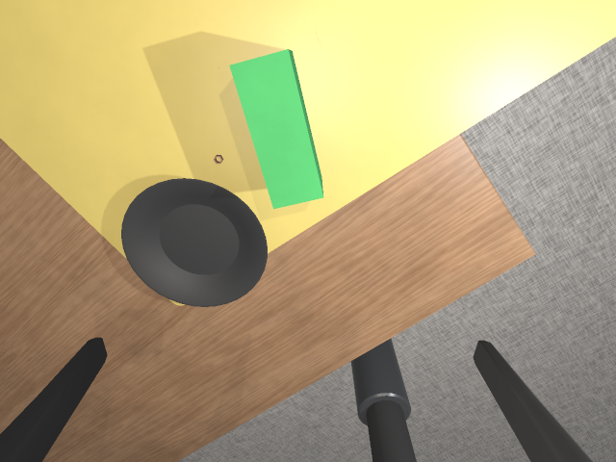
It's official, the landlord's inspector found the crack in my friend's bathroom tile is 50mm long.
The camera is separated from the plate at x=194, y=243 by 482mm.
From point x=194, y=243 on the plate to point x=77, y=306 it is 223mm.
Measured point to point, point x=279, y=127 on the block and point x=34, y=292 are 457mm apart.
